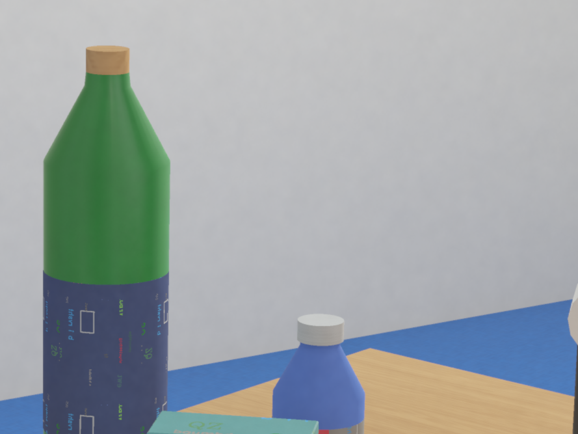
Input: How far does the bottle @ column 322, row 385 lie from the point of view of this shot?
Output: 1.44 metres.
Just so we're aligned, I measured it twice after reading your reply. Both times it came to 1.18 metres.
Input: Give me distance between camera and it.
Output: 1.18 metres.
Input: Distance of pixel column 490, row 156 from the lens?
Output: 4.53 metres.
